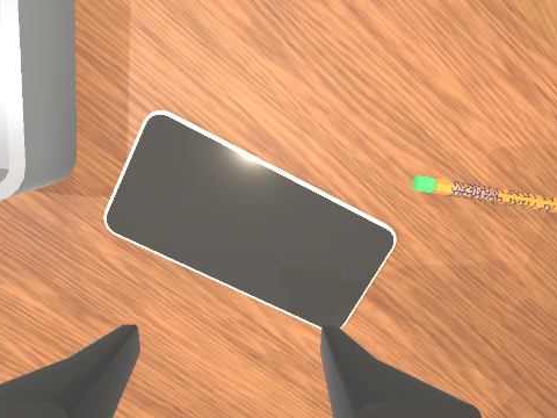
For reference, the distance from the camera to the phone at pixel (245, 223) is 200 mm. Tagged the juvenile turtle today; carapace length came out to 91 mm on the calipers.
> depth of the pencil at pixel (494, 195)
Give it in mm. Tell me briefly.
Depth: 205 mm.
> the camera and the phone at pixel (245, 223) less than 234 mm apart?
Yes
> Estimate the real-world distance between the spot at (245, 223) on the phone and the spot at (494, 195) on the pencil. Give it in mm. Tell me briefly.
Straight line: 140 mm.
